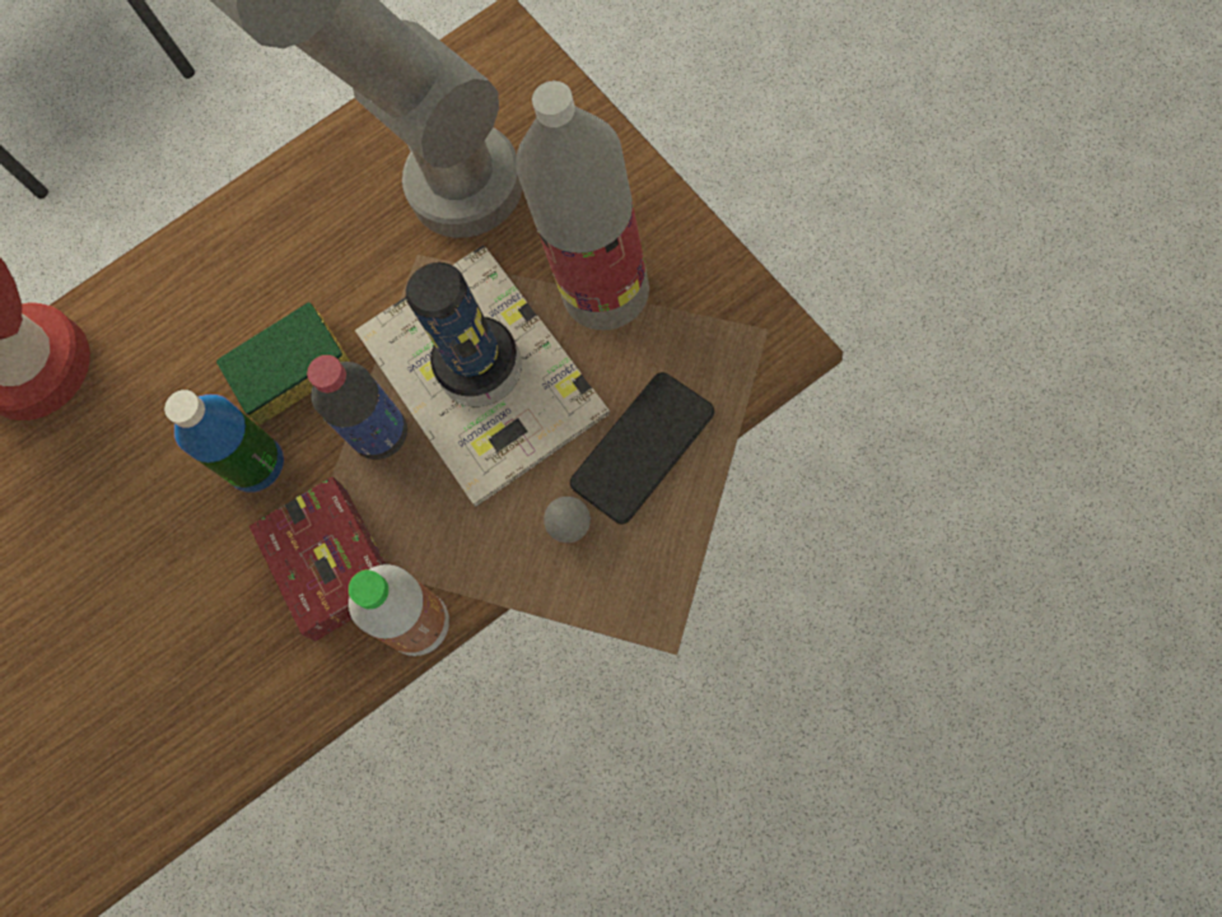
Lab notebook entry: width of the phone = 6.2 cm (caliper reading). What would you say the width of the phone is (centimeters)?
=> You said it's 6.2 centimetres.
